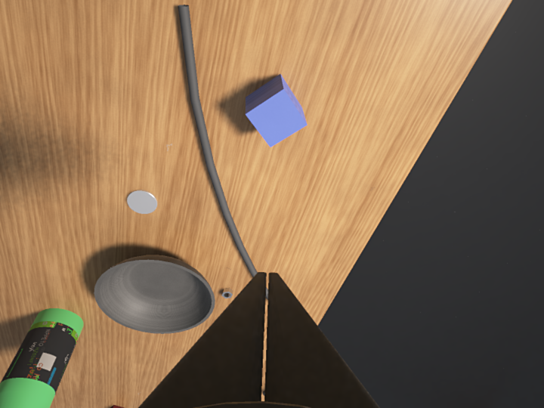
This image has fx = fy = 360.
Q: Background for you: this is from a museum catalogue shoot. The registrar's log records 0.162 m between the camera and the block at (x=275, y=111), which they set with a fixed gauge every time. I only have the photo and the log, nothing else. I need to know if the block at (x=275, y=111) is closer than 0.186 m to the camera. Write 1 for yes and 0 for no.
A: 1
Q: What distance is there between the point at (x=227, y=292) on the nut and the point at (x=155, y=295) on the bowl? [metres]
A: 0.052 m
